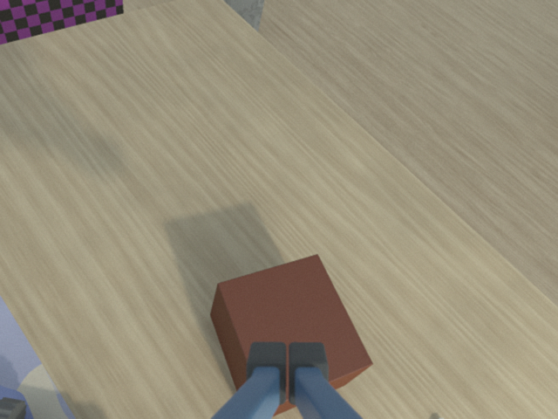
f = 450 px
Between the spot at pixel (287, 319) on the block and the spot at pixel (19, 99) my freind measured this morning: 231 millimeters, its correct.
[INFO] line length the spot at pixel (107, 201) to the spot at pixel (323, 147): 153 millimeters.
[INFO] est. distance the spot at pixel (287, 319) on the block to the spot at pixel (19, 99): 231 millimeters.
